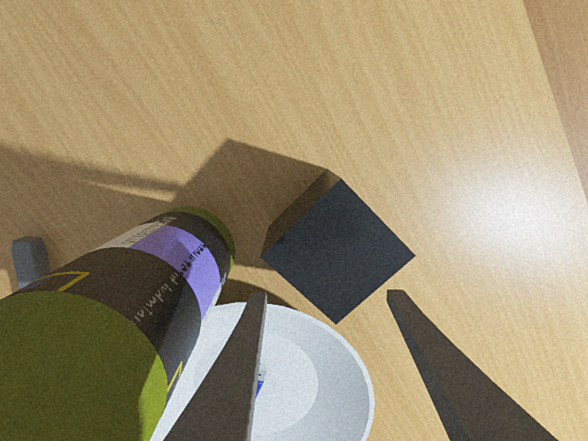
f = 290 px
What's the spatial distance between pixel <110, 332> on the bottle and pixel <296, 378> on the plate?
~16.6 cm
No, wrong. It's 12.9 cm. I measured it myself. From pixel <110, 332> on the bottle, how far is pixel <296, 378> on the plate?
According to the information above, 12.9 cm.
